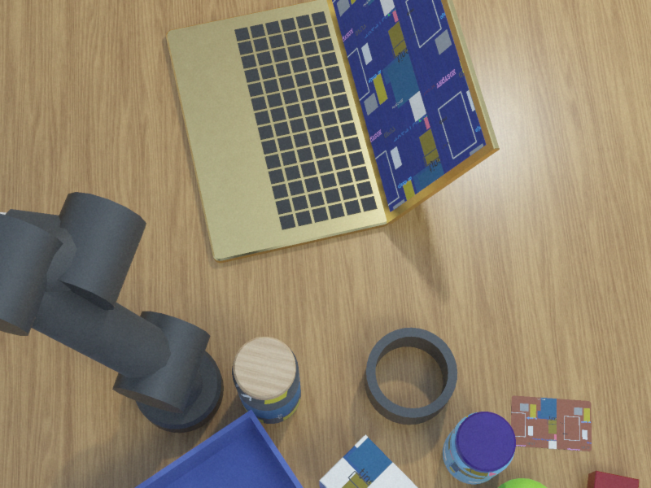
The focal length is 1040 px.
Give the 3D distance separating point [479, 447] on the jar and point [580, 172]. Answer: 37.8 cm
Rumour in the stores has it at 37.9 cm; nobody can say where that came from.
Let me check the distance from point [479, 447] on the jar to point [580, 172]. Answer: 37.8 cm
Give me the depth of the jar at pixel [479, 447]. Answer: 100.3 cm
